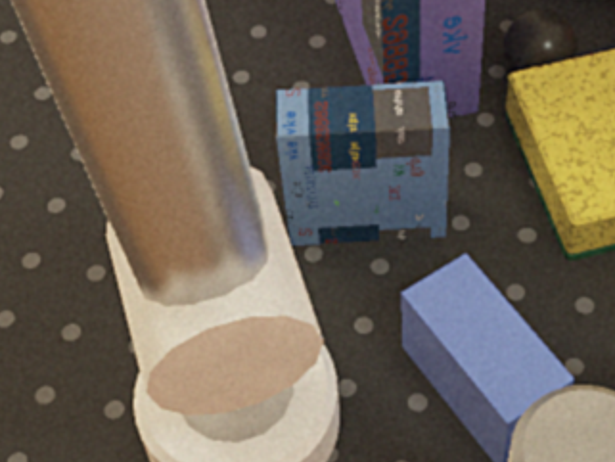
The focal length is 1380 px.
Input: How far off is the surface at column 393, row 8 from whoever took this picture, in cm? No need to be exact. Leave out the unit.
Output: 64
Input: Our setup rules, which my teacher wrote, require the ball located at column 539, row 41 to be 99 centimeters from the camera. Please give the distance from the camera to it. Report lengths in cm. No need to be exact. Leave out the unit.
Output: 70
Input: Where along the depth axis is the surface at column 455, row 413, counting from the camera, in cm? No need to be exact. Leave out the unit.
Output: 63
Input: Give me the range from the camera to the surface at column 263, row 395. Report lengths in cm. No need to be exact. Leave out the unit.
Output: 54
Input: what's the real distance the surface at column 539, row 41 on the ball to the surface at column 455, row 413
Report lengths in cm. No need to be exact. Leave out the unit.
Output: 20
